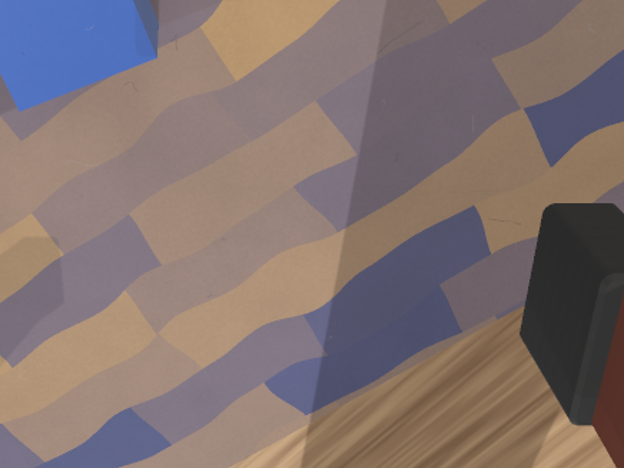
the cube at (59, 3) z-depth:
0.164m
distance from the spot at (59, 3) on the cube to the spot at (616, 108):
0.135m
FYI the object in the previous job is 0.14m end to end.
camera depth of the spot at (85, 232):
0.218m
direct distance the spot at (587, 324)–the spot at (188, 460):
0.183m
